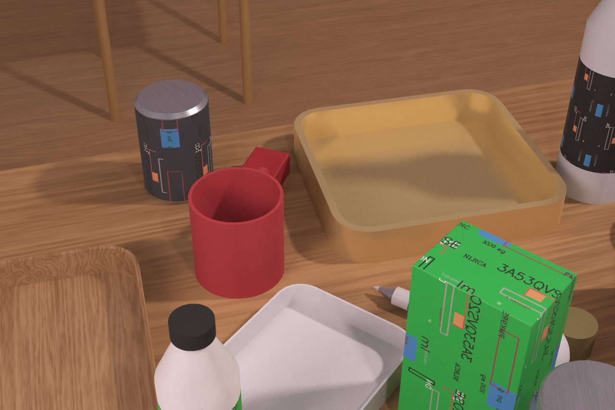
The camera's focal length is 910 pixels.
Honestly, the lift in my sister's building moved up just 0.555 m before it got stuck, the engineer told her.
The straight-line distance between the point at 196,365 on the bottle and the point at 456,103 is 0.583 m.
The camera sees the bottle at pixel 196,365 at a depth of 0.586 m.
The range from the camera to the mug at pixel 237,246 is 0.803 m.
